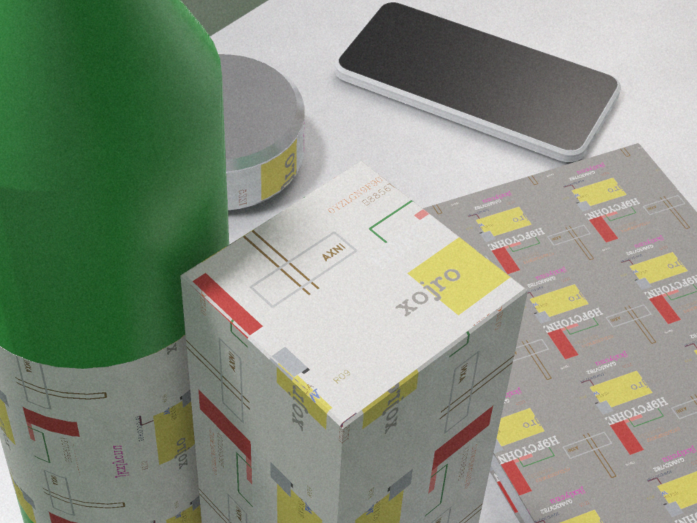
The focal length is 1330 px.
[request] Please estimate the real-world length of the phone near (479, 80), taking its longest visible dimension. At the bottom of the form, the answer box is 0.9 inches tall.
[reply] 5.6 inches.
